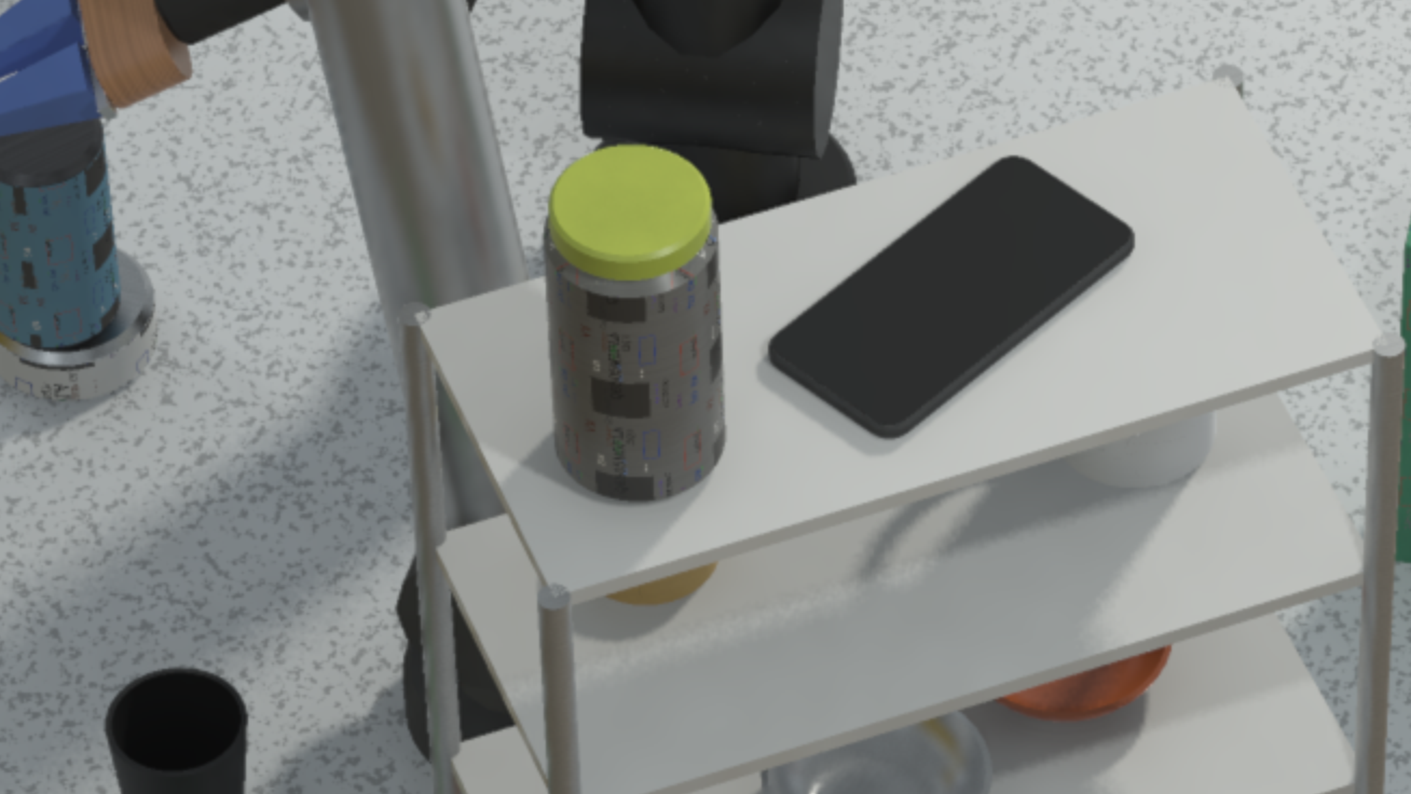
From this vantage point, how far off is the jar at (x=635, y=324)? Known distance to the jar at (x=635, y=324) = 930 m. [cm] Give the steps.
930 m can't be right, so I'll go by the picture.
Real span ≈ 7.1 cm
Endpoints: (548, 325), (721, 319)
Span in pixels = √((721 − 548)² + (325 − 319)²) = 173 px
Focal length ≈ 8810 px
Depth = focal length × real span ÷ span in pixels = 8810 × 7.1 ÷ 173 = 361.6 cm
